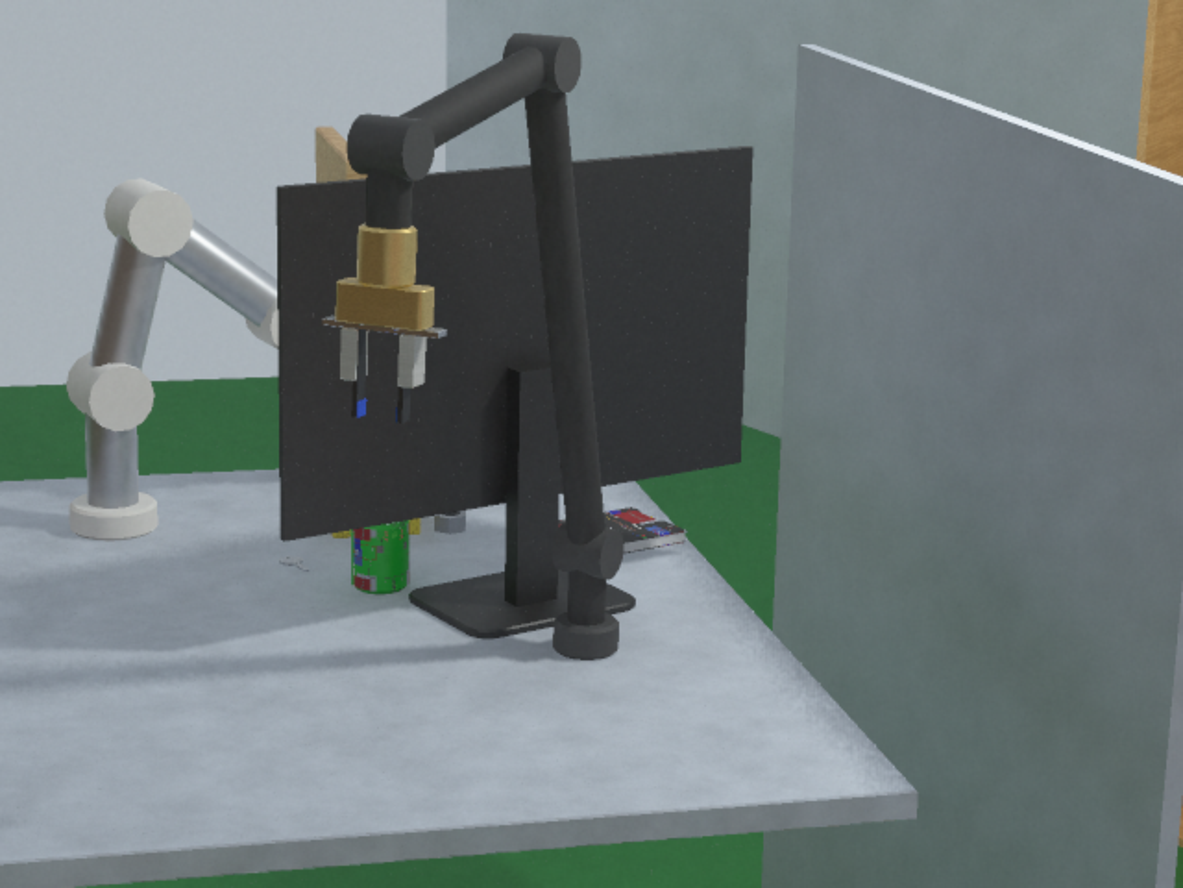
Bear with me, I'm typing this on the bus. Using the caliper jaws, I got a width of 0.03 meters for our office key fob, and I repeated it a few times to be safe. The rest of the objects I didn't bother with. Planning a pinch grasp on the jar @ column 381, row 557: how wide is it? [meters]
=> Somewhere near 0.07 meters.
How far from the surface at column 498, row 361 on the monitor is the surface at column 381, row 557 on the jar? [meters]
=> They're about 0.28 meters apart.
